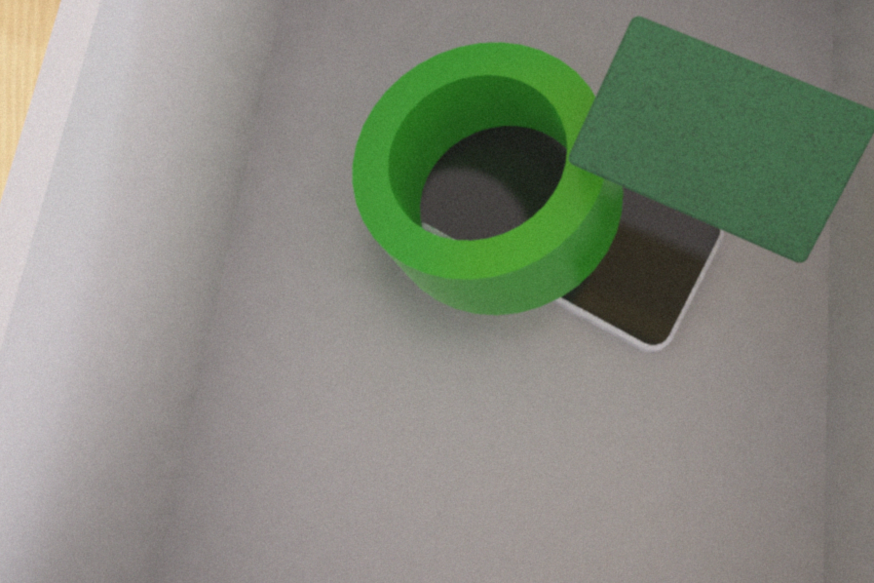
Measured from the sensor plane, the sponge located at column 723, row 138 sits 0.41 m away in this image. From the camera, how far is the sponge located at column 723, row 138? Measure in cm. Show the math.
Distance = 41.0 cm (as stated)
So the depth is 41.0 cm.
